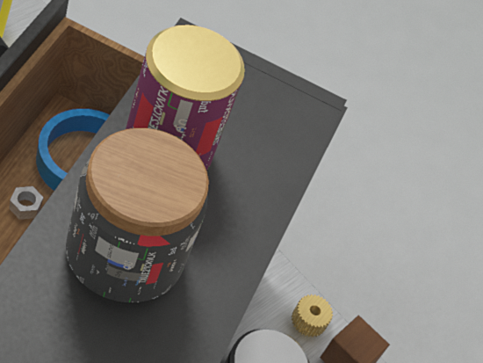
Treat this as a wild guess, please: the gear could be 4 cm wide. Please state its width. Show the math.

Depth ≈ 109.7 cm
Edges: (296, 307), (327, 324)
Apparent span = √((327 − 296)² + (324 − 307)²) = 35 px
Focal length ≈ 1030 px
True span = depth × apparent span / focal length = 109.7 × 35 / 1030 = 3.7 cm
